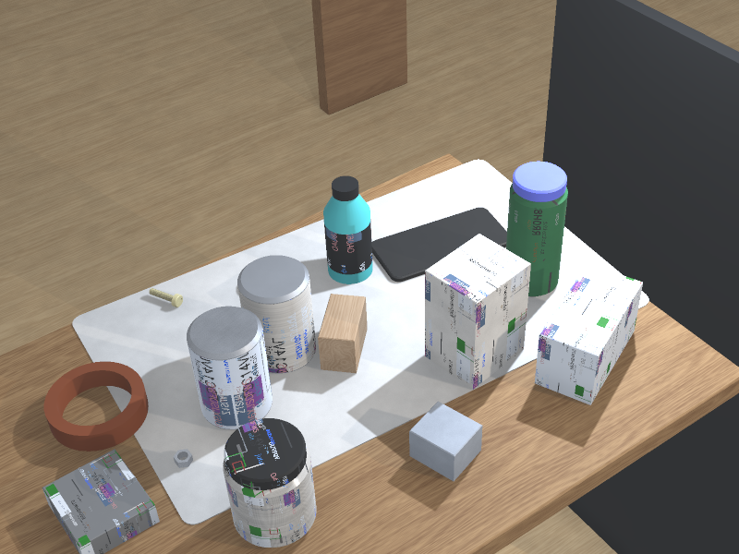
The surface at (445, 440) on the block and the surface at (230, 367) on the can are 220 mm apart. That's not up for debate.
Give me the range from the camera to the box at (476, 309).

1055 mm

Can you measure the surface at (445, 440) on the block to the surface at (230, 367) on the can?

220 mm

